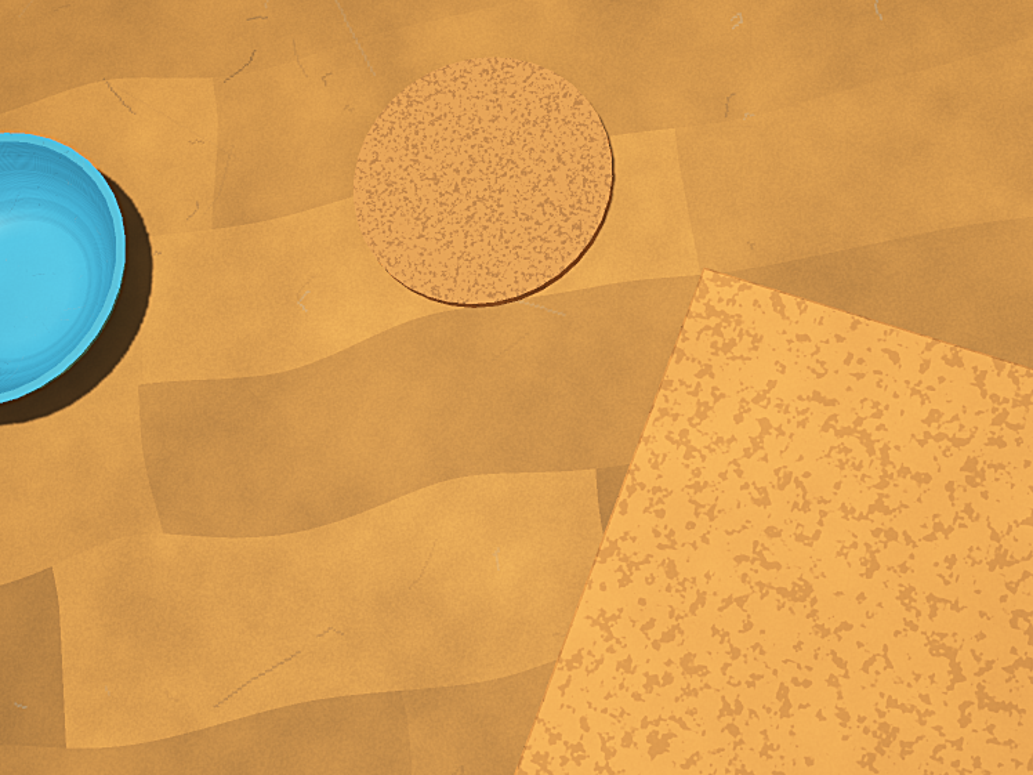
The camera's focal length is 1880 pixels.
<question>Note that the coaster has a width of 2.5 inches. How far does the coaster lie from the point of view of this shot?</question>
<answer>17.8 inches</answer>
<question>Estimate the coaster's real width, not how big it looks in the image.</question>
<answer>2.5 inches</answer>
